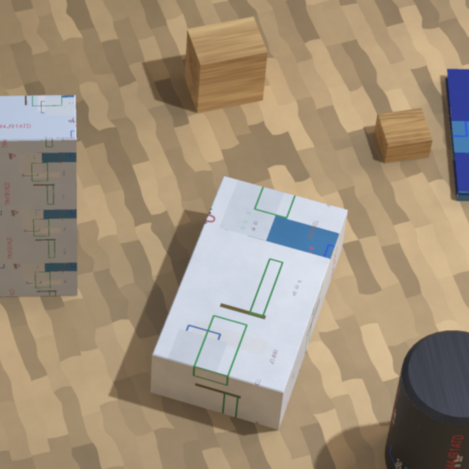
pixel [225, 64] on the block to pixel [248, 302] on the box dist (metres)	0.22
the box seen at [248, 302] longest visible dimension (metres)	0.17
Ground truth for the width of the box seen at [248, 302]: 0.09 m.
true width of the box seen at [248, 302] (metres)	0.09
